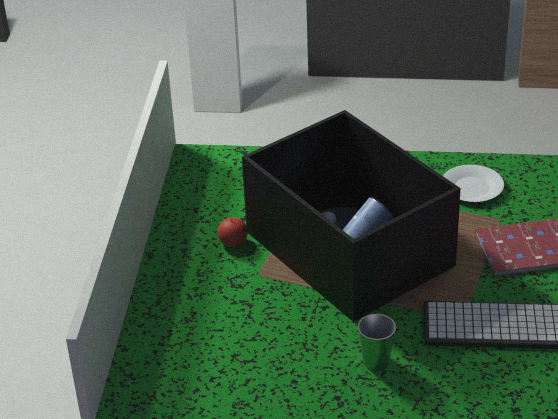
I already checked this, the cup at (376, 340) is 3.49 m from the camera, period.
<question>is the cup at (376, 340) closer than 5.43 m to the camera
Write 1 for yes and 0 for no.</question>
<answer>1</answer>
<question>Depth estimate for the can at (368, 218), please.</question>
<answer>Approx. 3.91 m.</answer>
